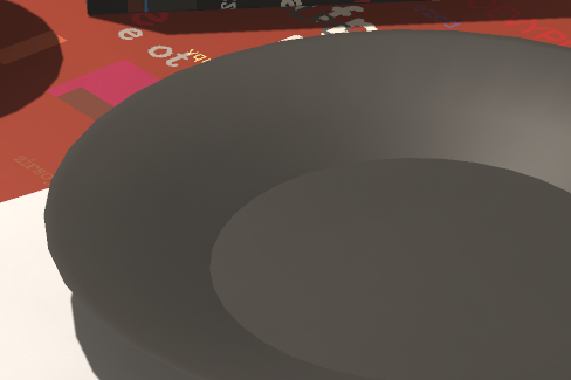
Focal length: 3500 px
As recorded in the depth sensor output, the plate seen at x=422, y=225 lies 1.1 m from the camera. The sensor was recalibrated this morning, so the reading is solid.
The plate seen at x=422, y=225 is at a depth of 1.1 m.
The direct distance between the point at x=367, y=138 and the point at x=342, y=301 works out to 0.093 m.
